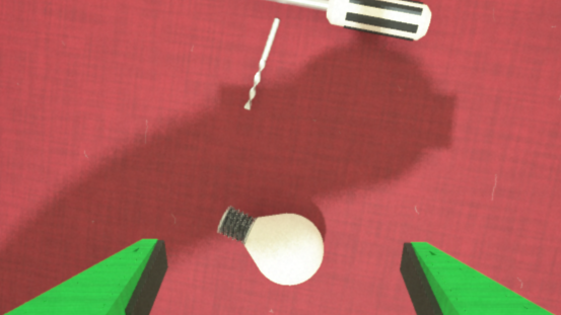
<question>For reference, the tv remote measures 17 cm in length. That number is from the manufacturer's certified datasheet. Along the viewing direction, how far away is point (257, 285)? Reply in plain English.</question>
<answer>In camera coordinates, point (257, 285) has a depth of 25.1 cm.</answer>
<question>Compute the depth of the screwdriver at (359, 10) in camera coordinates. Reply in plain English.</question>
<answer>The depth of the screwdriver at (359, 10) is 21.1 cm.</answer>
